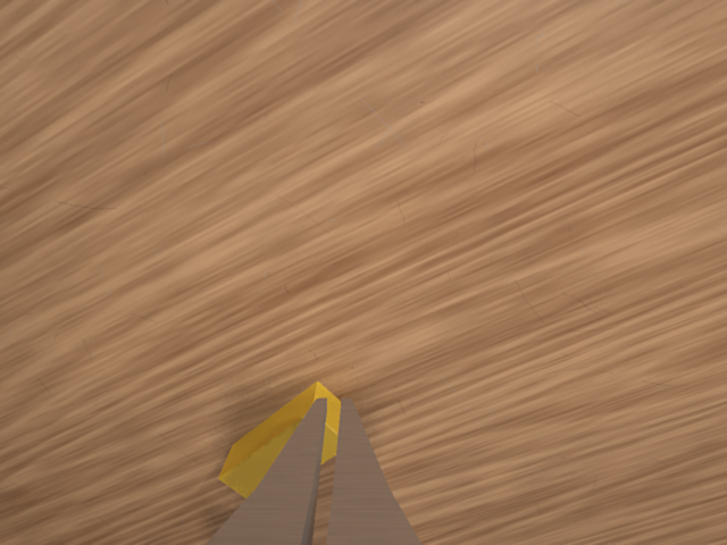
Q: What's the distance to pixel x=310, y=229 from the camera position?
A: 134 millimeters
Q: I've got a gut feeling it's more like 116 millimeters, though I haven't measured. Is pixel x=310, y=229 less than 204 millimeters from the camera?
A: yes
